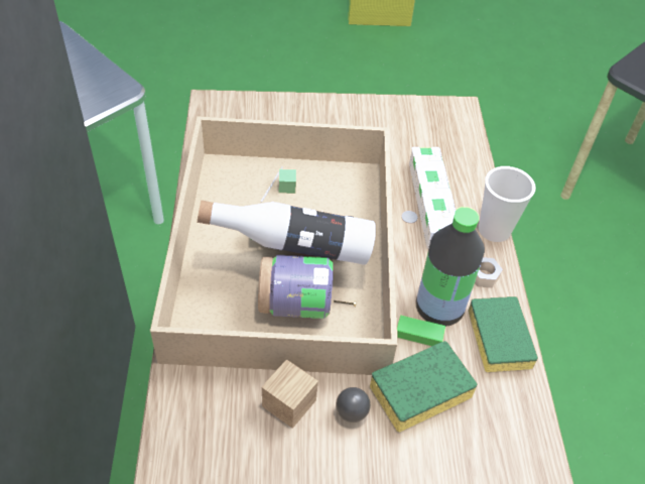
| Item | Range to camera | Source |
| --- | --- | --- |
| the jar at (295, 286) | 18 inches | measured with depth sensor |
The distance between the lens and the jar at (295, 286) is 18 inches.
